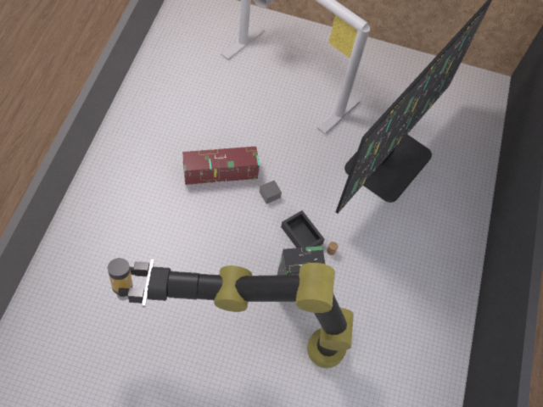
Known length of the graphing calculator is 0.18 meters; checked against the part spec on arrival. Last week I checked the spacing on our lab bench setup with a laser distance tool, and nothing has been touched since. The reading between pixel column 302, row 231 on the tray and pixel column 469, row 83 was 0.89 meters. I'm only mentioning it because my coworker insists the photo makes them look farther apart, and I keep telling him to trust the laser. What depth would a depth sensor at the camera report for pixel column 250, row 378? 1.92 meters.
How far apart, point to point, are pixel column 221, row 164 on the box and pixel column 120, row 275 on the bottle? 0.61 meters.
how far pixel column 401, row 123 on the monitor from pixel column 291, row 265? 0.55 meters.
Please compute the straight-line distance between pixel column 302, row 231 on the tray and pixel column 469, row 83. 0.89 meters.
